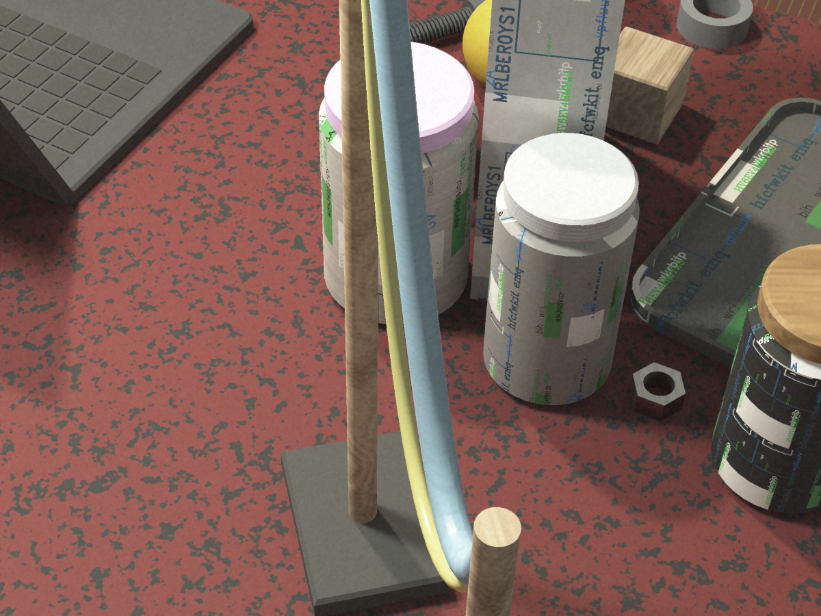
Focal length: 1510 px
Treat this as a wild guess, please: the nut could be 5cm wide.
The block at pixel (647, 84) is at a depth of 92cm.
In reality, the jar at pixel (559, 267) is 7cm wide.
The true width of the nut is 3cm.
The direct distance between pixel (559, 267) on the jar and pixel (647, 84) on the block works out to 24cm.
